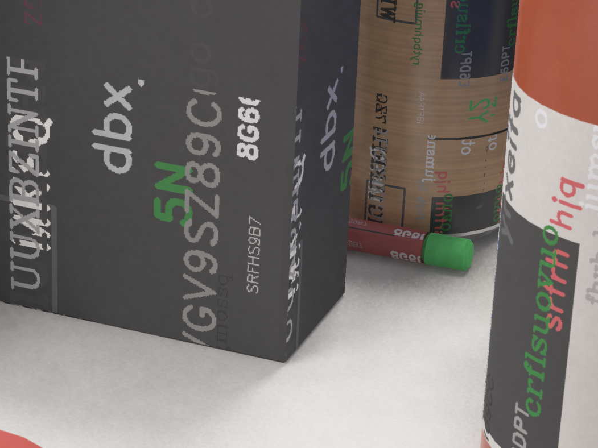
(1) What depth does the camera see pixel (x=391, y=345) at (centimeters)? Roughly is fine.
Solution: The camera is separated from pixel (x=391, y=345) by 49 cm.
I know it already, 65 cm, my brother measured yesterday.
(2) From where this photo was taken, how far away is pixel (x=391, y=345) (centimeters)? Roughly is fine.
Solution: Pixel (x=391, y=345) sits 65 cm from the camera.
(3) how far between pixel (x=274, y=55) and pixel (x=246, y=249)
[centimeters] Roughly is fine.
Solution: The straight-line distance between pixel (x=274, y=55) and pixel (x=246, y=249) is 6 cm.
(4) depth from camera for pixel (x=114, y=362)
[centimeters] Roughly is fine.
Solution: Pixel (x=114, y=362) sits 63 cm from the camera.
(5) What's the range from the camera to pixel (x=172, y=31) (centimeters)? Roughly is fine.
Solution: The distance from the camera to pixel (x=172, y=31) is 61 cm.
